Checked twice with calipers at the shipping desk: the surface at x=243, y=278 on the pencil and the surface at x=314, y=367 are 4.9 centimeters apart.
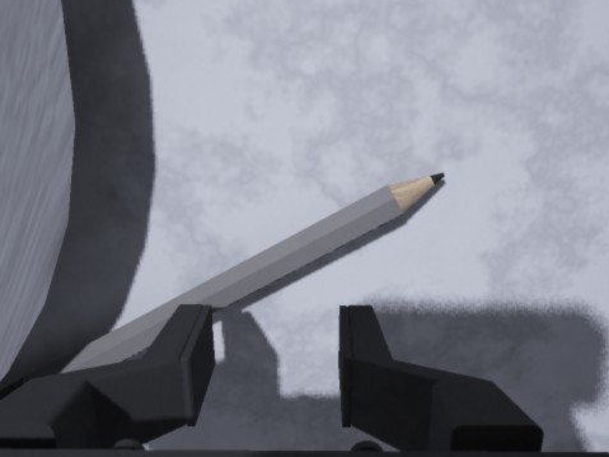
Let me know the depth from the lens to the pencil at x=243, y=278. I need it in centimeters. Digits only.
15.3
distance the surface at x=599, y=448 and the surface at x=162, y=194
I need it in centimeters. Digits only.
19.7
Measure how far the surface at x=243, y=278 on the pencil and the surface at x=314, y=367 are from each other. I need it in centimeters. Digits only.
4.9
